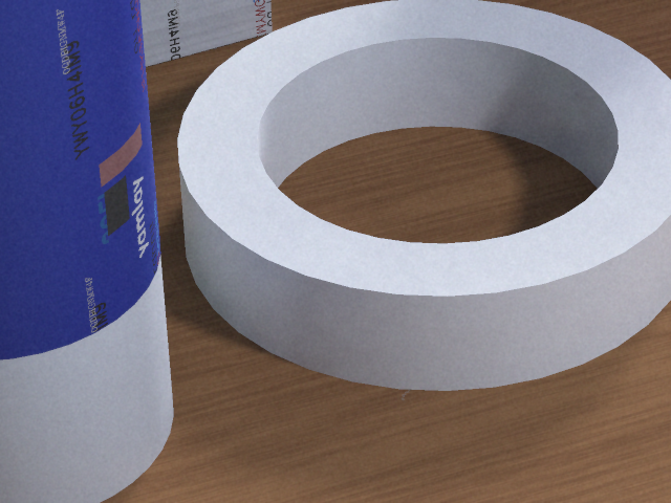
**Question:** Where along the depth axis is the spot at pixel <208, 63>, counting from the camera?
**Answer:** The camera is 57.3cm from the spot at pixel <208, 63>.

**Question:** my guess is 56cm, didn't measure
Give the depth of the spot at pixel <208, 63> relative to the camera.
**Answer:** It's about 57.3cm away.

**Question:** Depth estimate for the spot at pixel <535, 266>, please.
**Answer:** Roughly 46.8cm from the viewpoint.

